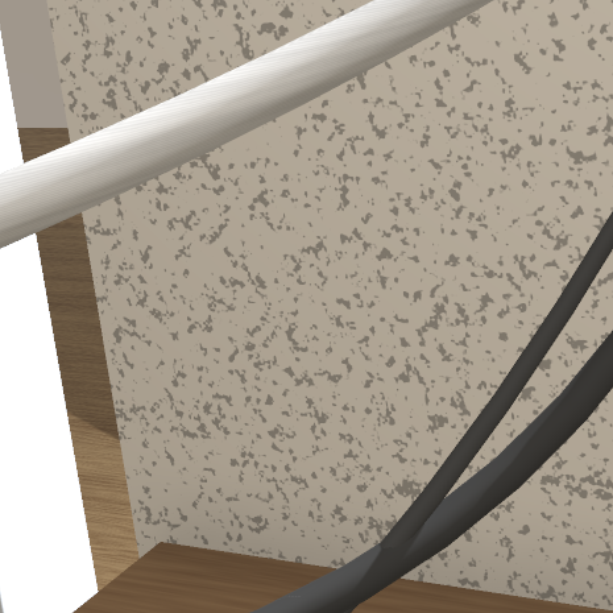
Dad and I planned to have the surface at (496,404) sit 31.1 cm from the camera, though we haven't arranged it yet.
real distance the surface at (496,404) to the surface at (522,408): 31.9 cm.
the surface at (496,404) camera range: 27.1 cm.
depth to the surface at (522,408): 58.7 cm.
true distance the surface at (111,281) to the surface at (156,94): 8 cm.
